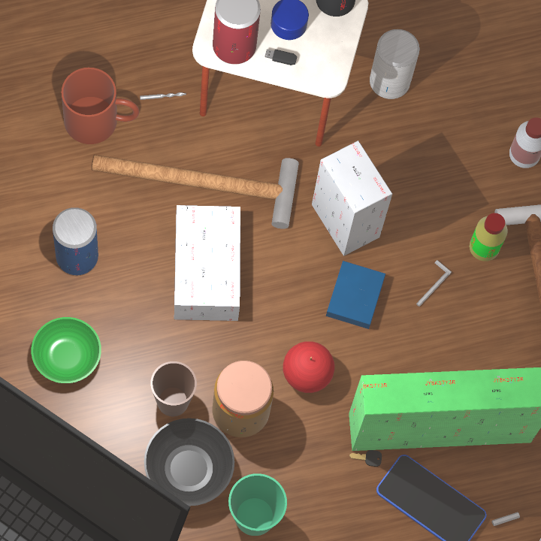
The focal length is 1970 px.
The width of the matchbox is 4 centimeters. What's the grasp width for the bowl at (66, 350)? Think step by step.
Distance from the camera ≈ 298.9 cm
Edges: (31, 350), (101, 350)
Size in pixels = 101 - 31 = 70 px
Physical size = distance from the camera * size in pixels / focal length = 298.9 * 70 / 1970 = 10.6 cm
